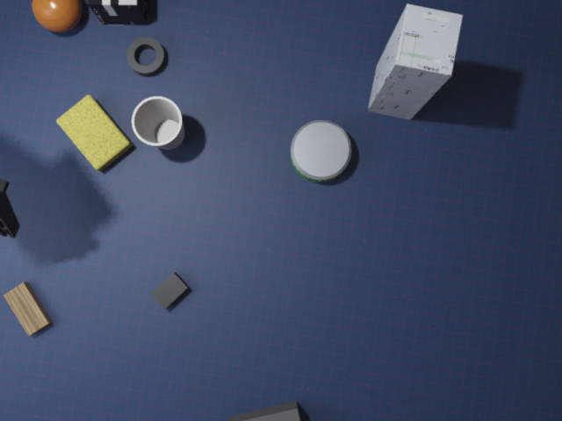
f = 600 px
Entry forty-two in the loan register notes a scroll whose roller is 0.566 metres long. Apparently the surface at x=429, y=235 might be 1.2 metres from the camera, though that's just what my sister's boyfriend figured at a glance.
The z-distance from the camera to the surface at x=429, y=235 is 0.862 metres.
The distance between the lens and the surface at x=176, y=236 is 0.862 metres.
